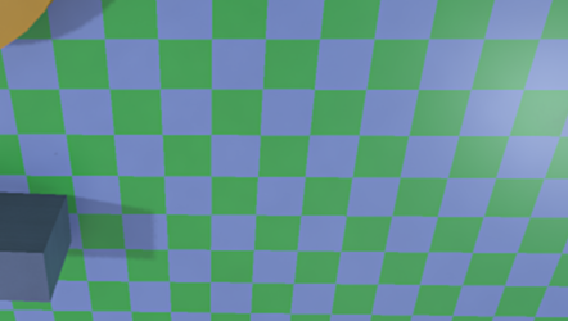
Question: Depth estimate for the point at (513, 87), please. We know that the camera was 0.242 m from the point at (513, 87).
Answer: 0.242 m.

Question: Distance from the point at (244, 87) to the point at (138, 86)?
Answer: Approx. 0.042 m.

